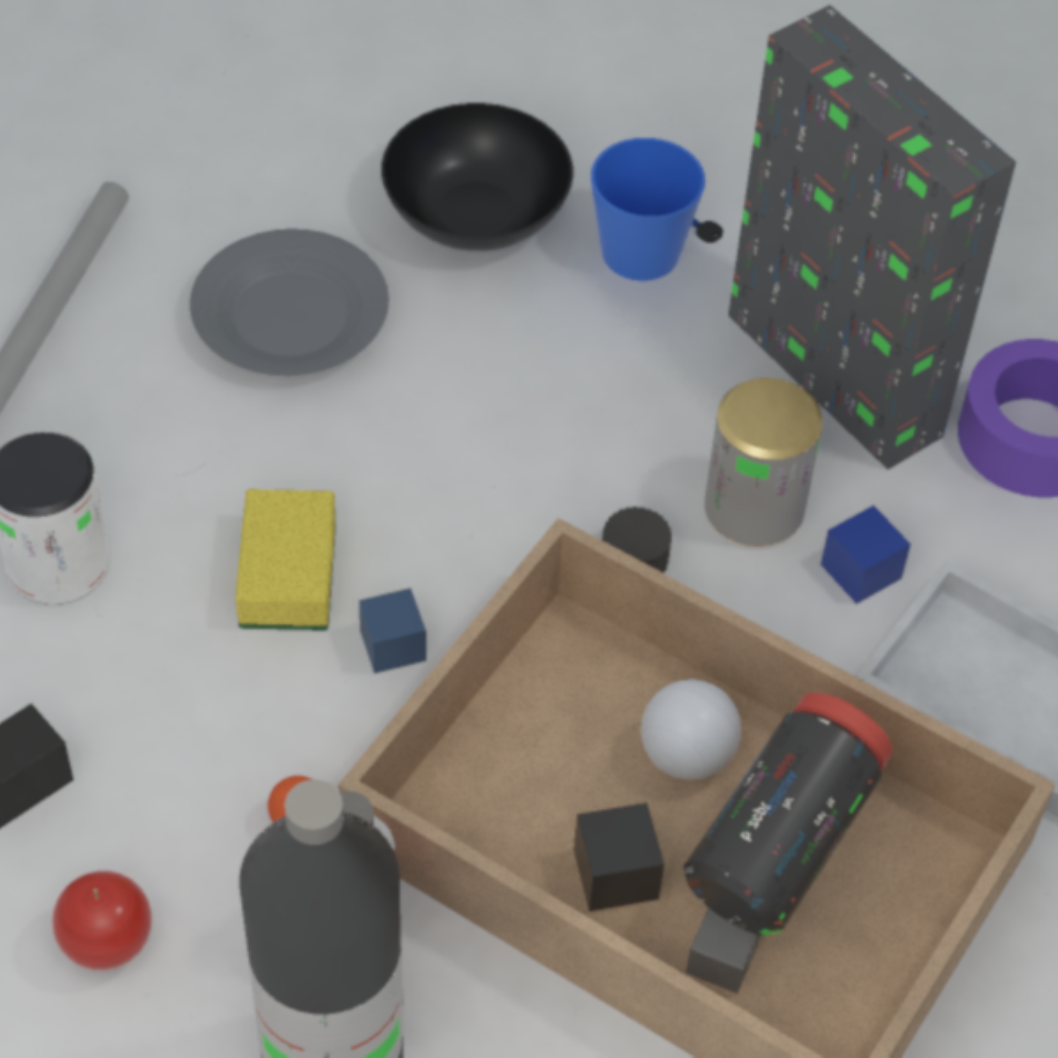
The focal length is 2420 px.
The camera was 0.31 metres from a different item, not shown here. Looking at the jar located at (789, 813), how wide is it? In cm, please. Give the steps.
Distance from the camera ≈ 150.3 cm
Opposite edges: (741, 781), (837, 844)
Span in the image = sqrt((837 - 741)^2 + (844 - 781)^2) = 115 px
Actual span = distance from the camera * span in the image / focal length = 150.3 * 115 / 2420 = 7.1 cm
